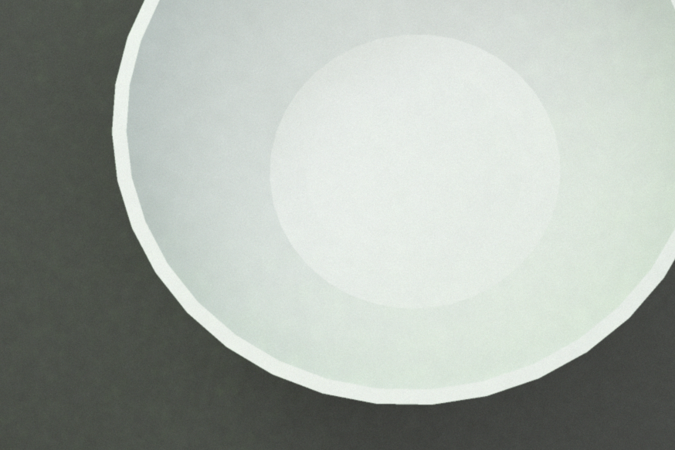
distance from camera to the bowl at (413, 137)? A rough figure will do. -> About 39 centimetres.
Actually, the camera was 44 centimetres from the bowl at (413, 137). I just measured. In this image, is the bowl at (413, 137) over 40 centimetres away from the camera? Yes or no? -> Yes.
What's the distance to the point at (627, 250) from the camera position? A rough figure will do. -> About 40 centimetres.
